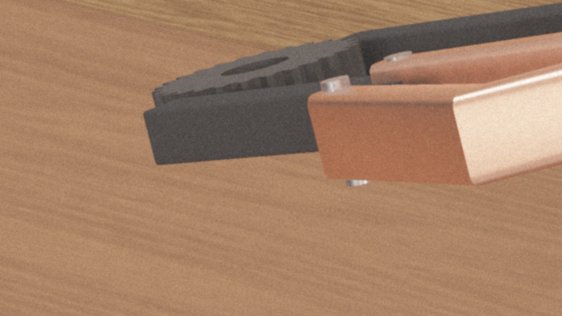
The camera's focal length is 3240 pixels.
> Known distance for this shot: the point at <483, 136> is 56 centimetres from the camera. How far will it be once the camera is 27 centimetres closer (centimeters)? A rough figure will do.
29
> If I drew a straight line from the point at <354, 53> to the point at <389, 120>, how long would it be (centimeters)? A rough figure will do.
10
